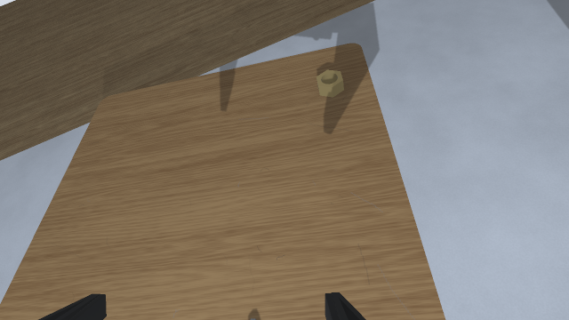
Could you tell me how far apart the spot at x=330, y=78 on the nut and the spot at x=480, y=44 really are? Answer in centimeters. 11.8
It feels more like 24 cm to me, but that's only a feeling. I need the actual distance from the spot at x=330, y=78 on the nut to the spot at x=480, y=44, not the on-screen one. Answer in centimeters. 11.8
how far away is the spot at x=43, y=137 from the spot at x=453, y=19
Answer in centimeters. 212
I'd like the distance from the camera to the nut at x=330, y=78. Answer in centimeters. 25.2
